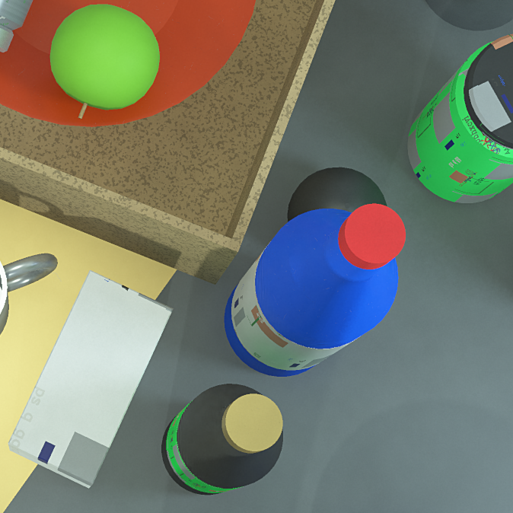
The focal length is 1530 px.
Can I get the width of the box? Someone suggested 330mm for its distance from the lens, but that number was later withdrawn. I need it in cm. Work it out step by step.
Depth ≈ 96.4 cm
Edge pixels: (47, 359), (131, 398)
Size in pixels = sqrt((131 - 47)^2 + (398 - 359)^2) = 93 px
Actual size = depth * size in pixels / focal length = 96.4 * 93 / 1530 = 5.9 cm
